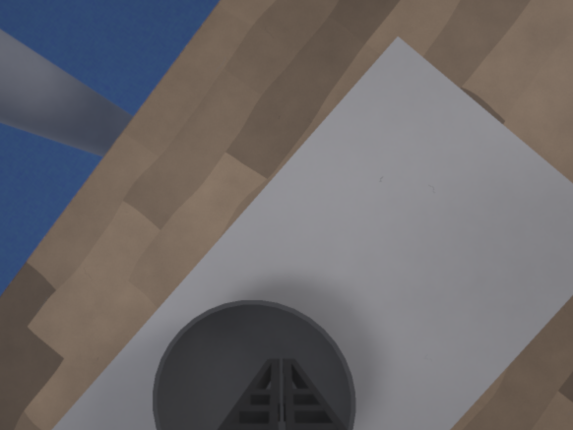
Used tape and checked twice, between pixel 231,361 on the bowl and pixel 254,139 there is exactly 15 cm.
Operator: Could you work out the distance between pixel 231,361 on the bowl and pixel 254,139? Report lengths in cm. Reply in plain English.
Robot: Based on your figure, 15 cm.
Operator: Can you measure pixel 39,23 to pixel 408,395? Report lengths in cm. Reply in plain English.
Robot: Straight line: 118.1 cm.
